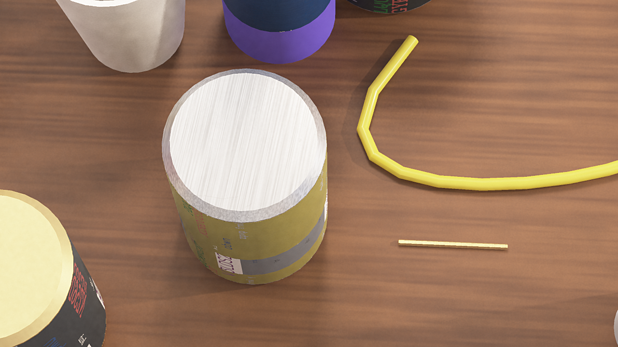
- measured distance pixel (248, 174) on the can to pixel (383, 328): 13 cm.
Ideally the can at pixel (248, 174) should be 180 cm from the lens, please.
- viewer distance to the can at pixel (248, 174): 67 cm.
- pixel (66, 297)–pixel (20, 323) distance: 2 cm.
